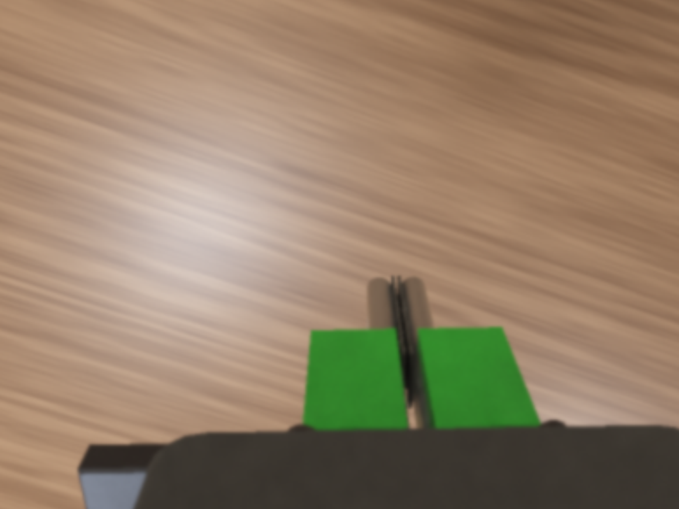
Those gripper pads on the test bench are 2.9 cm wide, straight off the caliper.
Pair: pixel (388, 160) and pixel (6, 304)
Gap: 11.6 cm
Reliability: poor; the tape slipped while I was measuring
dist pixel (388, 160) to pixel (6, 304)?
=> 14.4 cm or so.
